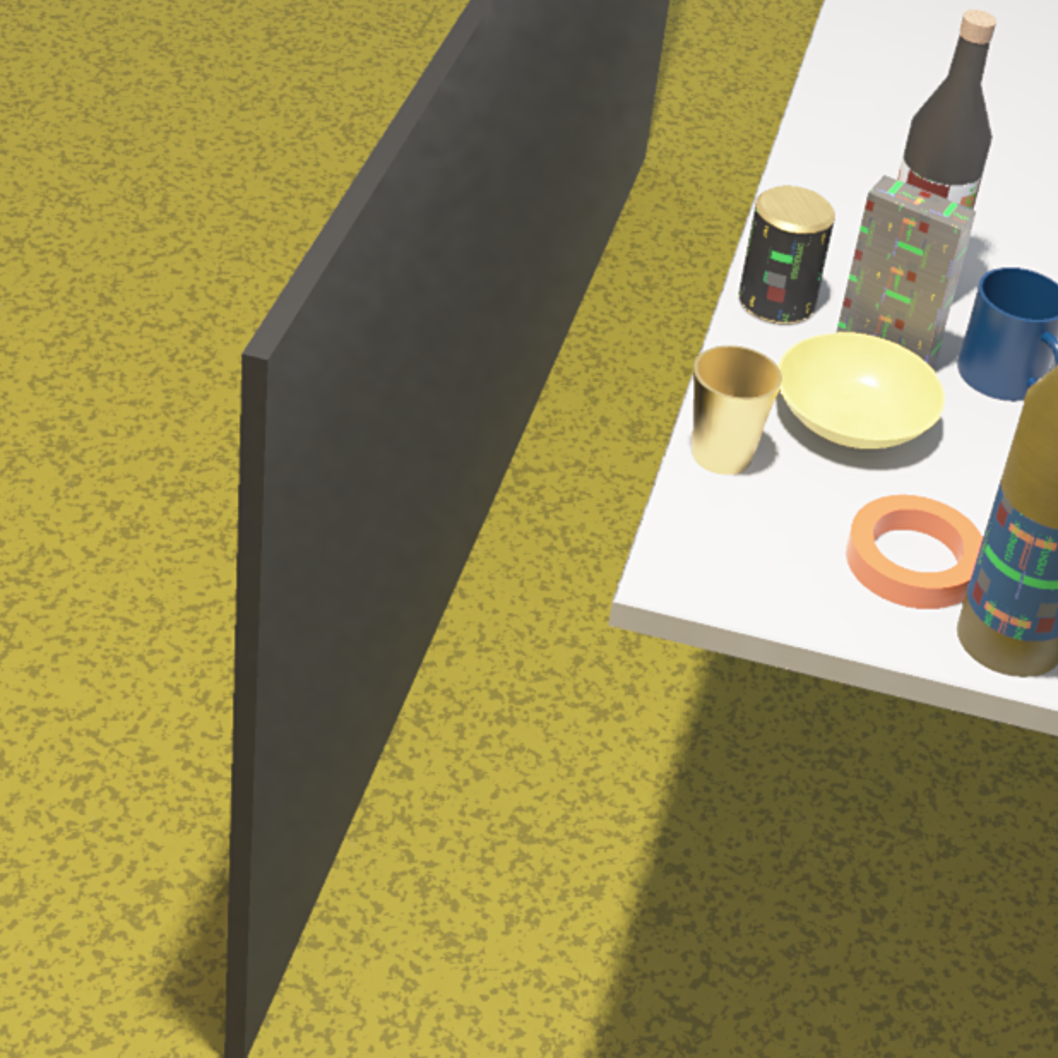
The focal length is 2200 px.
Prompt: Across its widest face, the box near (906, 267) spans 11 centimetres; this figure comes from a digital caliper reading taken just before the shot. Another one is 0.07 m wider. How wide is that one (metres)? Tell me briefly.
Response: That comes to 0.18 m.

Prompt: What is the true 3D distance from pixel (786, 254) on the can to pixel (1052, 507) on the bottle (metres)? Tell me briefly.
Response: I get 0.52 m.

